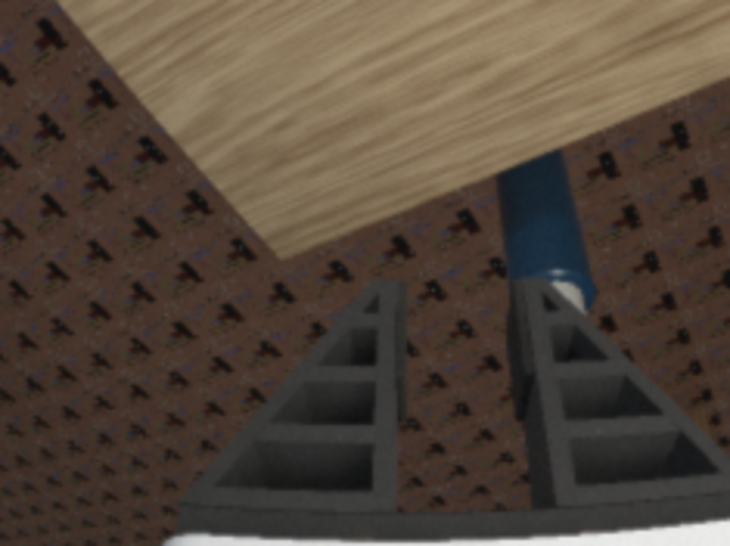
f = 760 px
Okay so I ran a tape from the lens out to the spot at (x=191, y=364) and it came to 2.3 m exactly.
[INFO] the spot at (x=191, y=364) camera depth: 2.3 m.
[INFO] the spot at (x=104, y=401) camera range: 2.5 m.
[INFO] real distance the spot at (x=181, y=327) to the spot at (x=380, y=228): 0.7 m.
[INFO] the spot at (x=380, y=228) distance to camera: 1.8 m.
